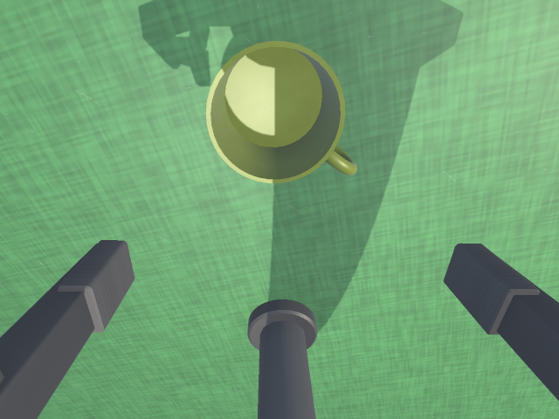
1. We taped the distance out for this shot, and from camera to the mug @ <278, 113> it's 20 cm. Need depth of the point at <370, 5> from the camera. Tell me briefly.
Depth: 17.5 cm.
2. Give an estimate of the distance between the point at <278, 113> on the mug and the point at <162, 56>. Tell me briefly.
Straight line: 8.1 cm.
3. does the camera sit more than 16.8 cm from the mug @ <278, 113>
yes
